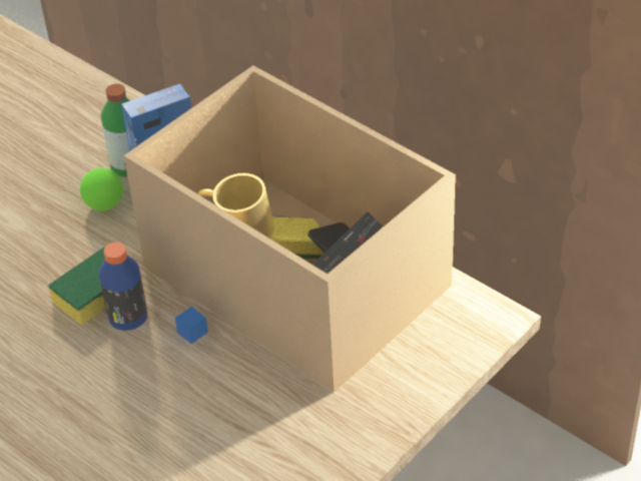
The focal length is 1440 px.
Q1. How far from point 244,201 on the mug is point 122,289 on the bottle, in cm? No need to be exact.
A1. 21 centimetres.

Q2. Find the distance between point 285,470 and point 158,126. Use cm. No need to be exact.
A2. 60 centimetres.

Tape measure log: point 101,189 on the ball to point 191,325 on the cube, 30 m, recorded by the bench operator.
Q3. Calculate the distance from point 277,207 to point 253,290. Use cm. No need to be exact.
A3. 29 centimetres.

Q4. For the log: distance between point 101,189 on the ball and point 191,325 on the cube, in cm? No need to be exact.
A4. About 30 centimetres, going by the photo. Is 30 m a typo?

